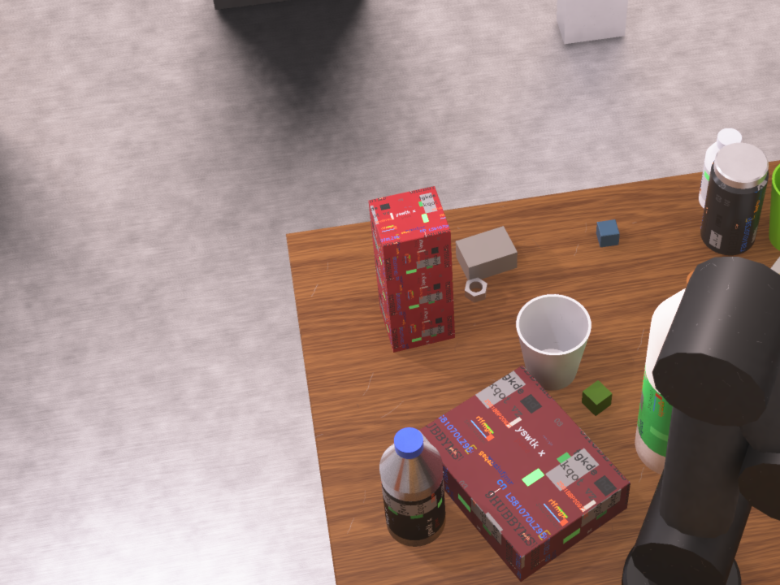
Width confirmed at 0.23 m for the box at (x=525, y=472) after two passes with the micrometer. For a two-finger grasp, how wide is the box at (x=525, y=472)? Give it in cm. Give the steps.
Actual size ≈ 23.0 cm (as stated)
Answer: 23.0 cm
